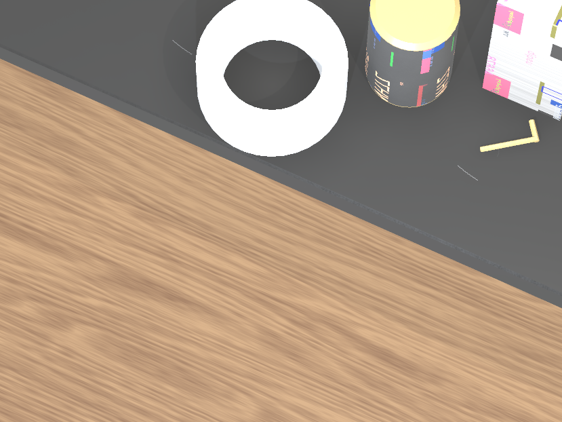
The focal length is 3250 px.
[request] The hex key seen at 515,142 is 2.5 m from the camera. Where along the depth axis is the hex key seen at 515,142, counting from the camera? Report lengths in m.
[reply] It's 2.5 m.
